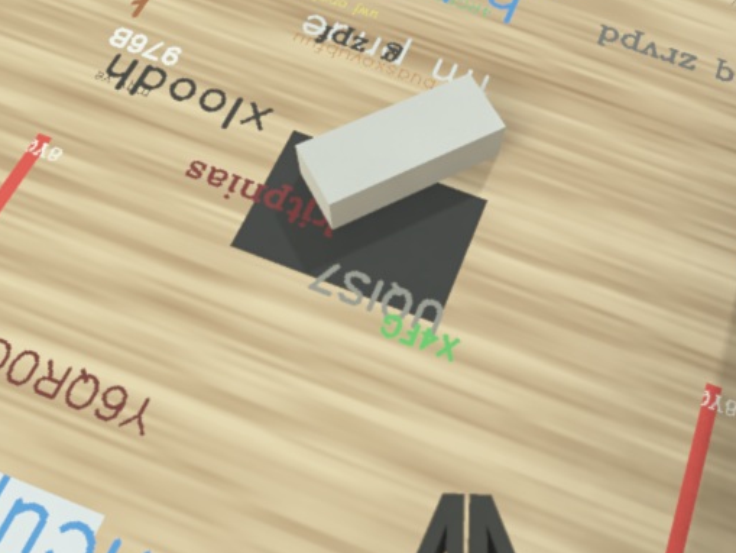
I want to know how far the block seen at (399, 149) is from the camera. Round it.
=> 21 cm
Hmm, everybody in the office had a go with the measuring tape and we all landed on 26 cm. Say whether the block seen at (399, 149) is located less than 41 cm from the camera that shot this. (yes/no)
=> yes
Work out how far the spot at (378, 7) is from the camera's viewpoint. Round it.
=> 31 cm
